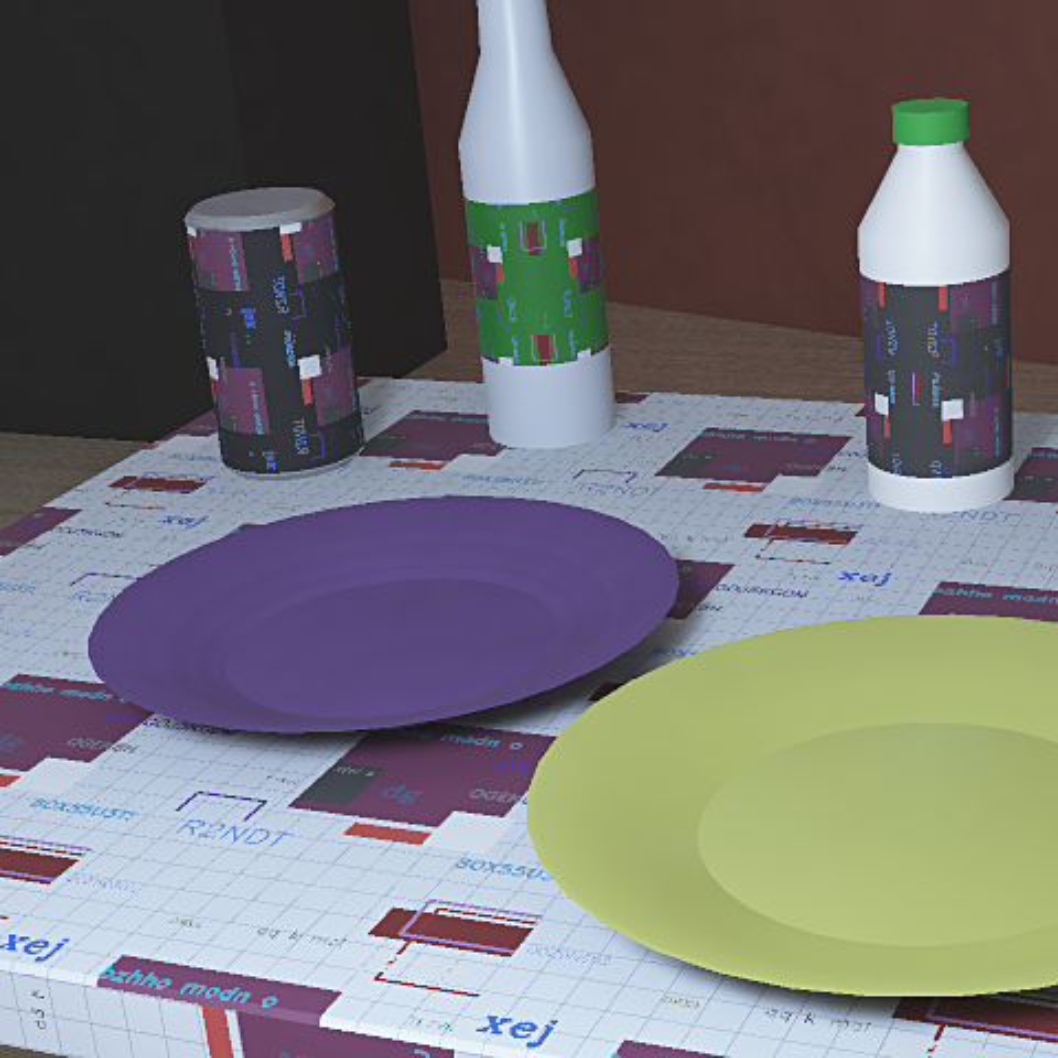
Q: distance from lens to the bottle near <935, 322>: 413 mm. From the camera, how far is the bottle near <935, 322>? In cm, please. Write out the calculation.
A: Depth ≈ 41.3 cm (your figure)
No estimate is needed, so the answer is 41.3 cm.
